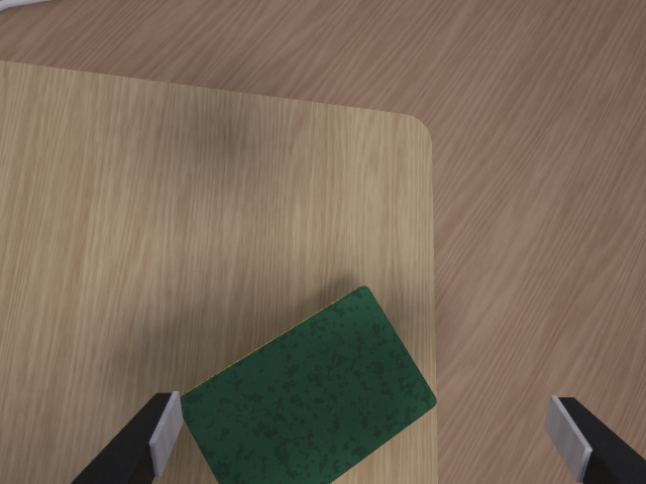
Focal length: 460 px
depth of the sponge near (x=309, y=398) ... 20 cm
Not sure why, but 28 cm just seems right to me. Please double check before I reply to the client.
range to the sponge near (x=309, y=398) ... 20 cm
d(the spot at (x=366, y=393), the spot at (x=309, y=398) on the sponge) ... 2.6 cm
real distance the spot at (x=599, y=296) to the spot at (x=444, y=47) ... 18.6 cm
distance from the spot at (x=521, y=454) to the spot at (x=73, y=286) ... 25.1 cm
